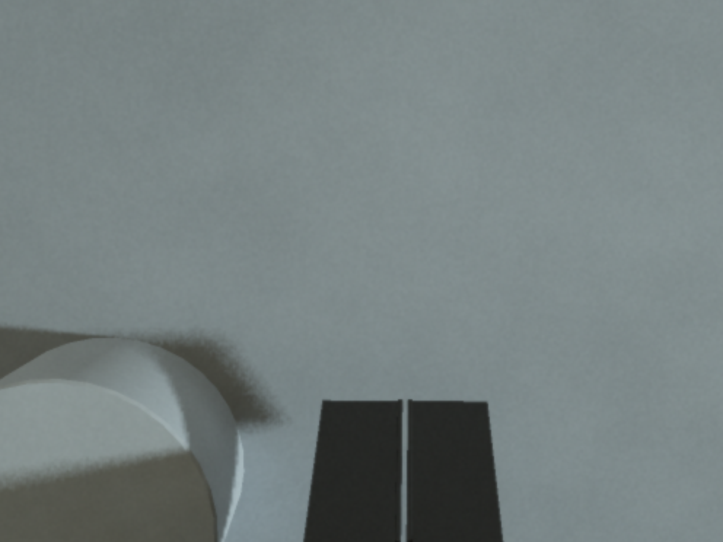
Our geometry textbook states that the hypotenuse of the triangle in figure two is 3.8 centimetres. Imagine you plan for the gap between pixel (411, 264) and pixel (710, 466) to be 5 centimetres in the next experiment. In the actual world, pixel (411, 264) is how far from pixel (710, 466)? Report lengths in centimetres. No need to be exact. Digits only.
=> 6
